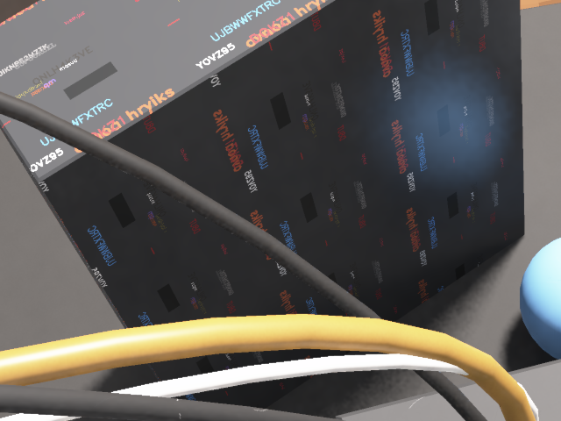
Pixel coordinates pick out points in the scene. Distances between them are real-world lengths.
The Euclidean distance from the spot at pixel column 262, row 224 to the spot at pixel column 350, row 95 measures 5.4 cm.
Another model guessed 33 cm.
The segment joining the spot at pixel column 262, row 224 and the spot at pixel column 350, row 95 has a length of 5.4 cm.
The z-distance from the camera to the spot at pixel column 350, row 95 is 39.3 cm.
